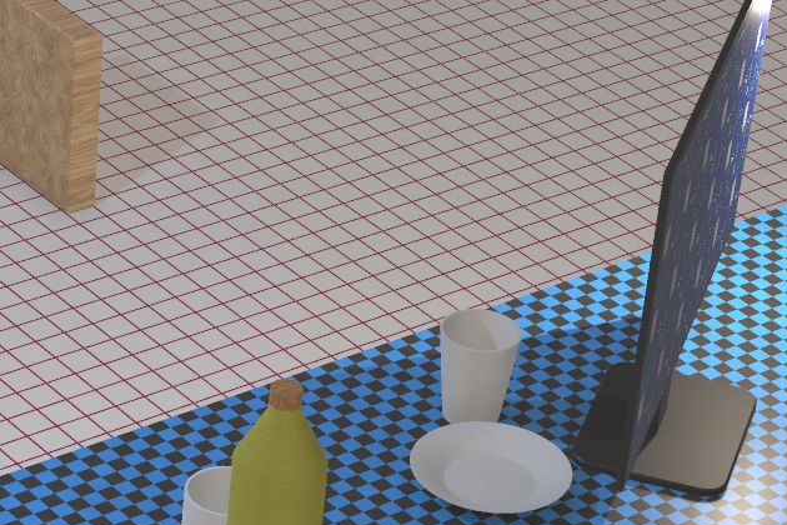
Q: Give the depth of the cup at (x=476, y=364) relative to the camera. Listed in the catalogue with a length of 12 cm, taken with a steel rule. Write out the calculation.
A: Actual size = 12.0 cm (from the question)
Edge pixels: (480, 309), (480, 420)
Apparent size = 420 - 309 = 111 px
Focal length ≈ 3420 px
Depth = focal length * actual size / apparent size = 3420 * 12.0 / 111 = 369.7 cm
